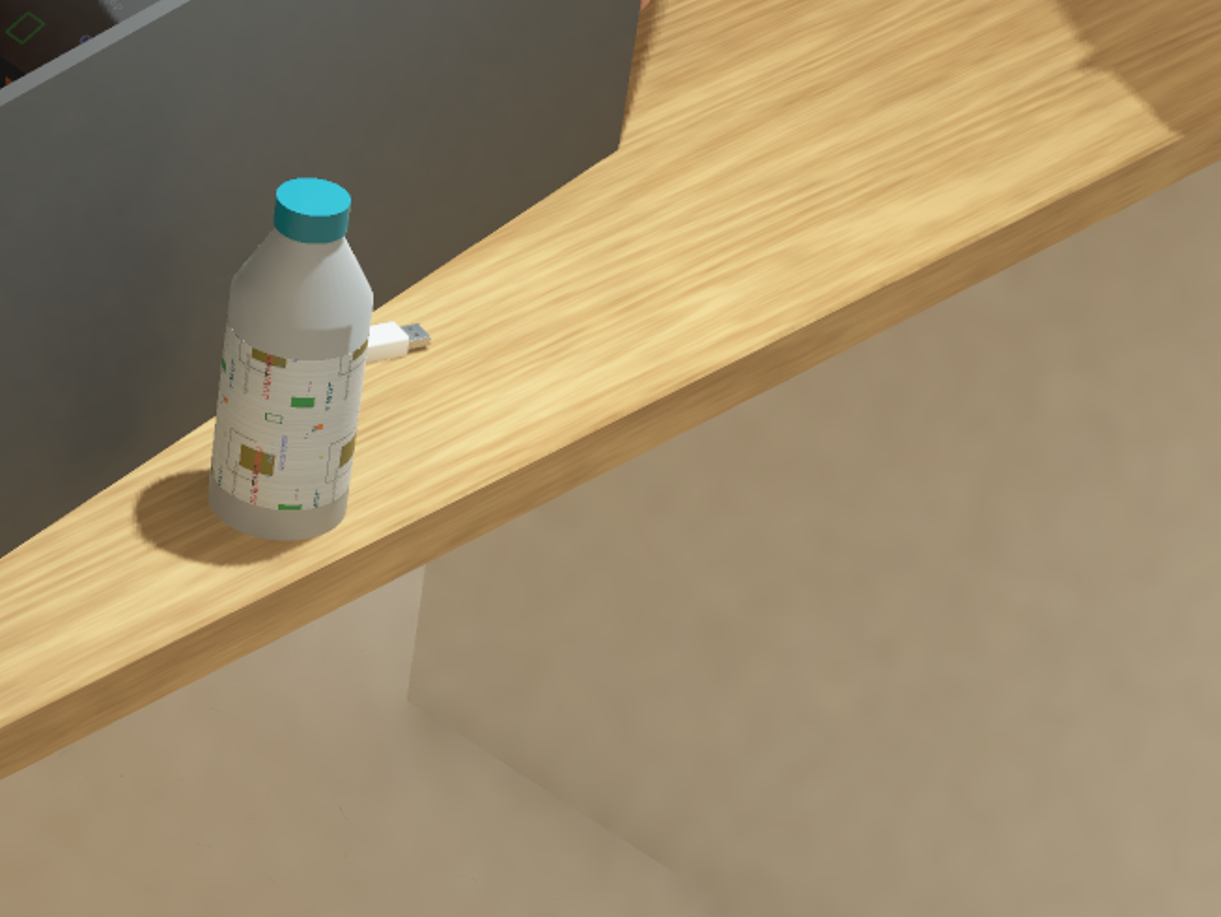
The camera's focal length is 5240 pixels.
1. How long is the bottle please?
~0.15 metres
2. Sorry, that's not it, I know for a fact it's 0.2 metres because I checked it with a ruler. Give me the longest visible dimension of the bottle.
0.2 metres
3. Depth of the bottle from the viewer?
~2.74 metres
